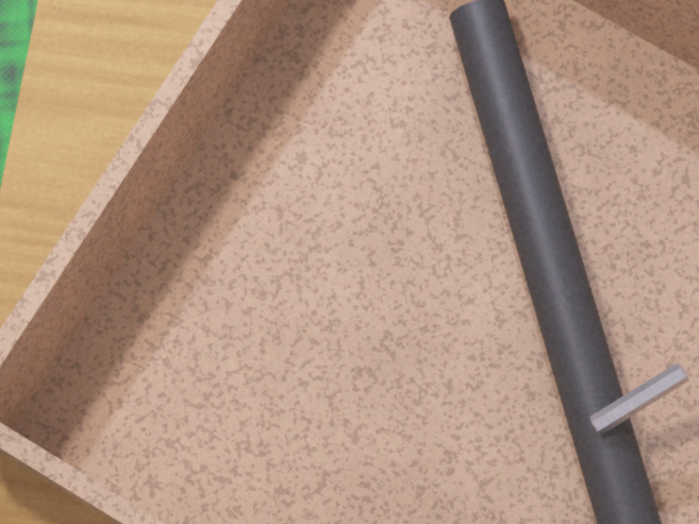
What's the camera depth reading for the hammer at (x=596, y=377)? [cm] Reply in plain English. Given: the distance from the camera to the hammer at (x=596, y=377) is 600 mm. No need to estimate: it's 60 cm.
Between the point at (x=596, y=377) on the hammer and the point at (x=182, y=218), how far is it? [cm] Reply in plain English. I get 14.3 cm.
